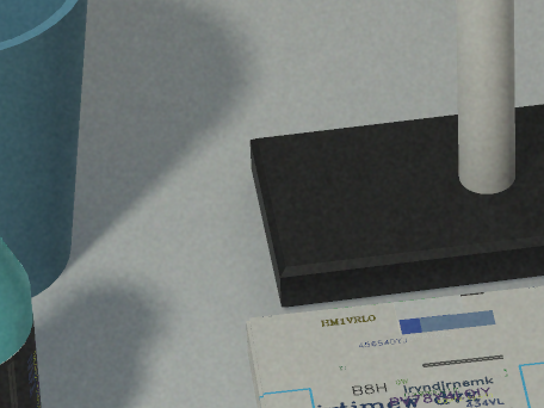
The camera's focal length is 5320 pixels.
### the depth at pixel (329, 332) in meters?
roughly 1.5 m

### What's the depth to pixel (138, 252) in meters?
roughly 1.5 m

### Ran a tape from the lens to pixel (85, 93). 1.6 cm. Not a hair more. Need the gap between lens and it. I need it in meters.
About 1.6 m, going by the photo. Is 1.6 cm a typo?

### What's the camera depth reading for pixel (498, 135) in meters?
roughly 1.5 m

